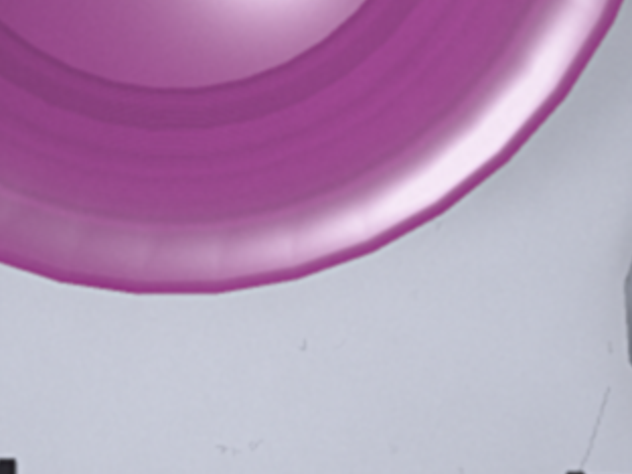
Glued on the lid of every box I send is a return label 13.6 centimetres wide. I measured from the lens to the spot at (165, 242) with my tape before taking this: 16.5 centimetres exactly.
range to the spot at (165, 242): 16.5 centimetres
